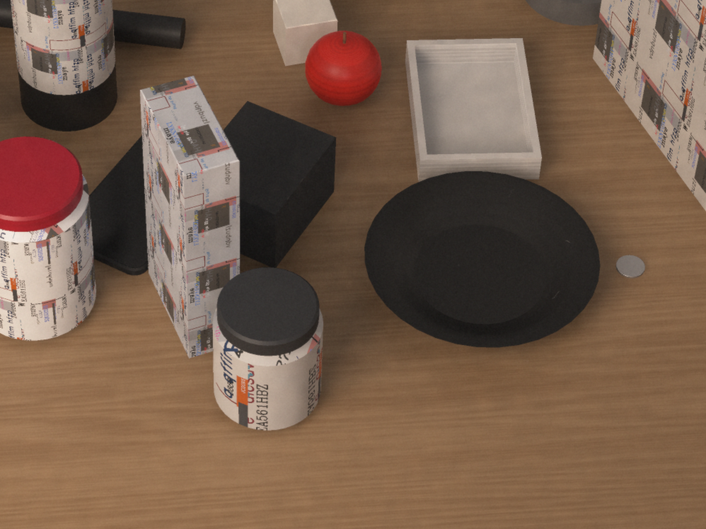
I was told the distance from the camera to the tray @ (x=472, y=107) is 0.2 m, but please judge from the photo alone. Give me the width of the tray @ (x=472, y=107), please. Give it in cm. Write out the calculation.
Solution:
Distance from the camera ≈ 178.5 cm
Opposite edges: (410, 110), (533, 108)
Span in pixels = √((533 − 410)² + (110 − 108)²) = 123 px
Focal length ≈ 2310 px
Actual span = distance from the camera × span in pixels / focal length = 178.5 × 123 / 2310 = 9.5 cm
